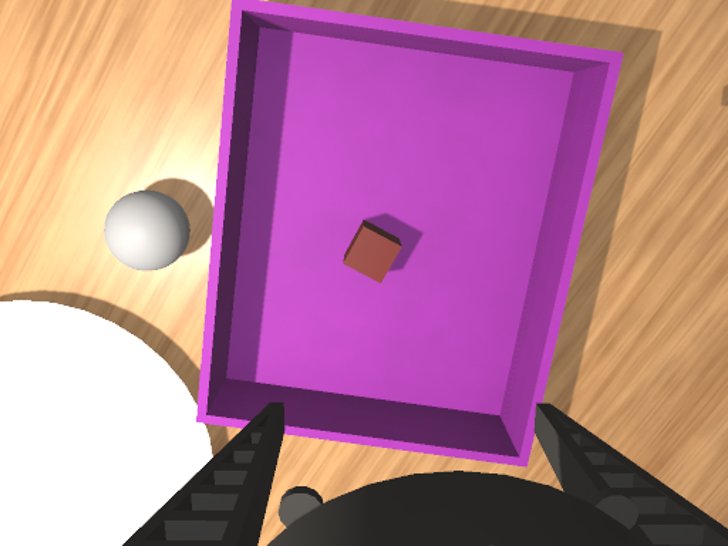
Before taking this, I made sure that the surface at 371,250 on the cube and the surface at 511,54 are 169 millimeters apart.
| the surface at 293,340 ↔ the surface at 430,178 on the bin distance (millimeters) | 177 |
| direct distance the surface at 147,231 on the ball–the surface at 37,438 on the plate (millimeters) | 247 |
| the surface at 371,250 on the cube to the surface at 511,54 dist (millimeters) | 169 |
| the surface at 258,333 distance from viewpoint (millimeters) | 473 |
